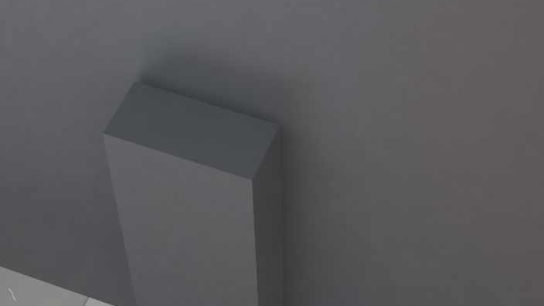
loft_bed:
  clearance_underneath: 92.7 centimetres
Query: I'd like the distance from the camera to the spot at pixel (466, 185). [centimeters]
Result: 42.3 centimetres
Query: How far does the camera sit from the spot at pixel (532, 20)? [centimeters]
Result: 35.2 centimetres
